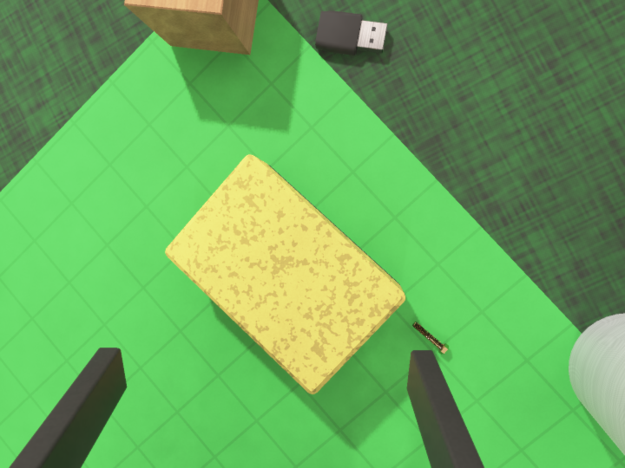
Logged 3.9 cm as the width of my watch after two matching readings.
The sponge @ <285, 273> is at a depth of 17.8 cm.
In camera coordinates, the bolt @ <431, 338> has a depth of 19.7 cm.
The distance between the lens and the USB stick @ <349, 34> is 19.6 cm.
